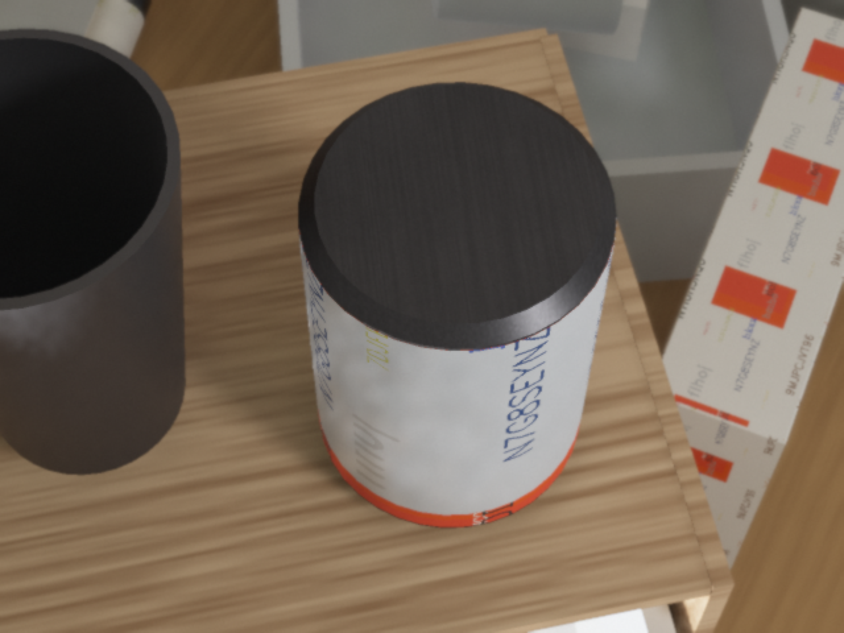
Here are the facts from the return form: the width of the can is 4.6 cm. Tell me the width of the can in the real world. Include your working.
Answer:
Physical span = 4.6 cm (from the question)
So the width is 4.6 cm.
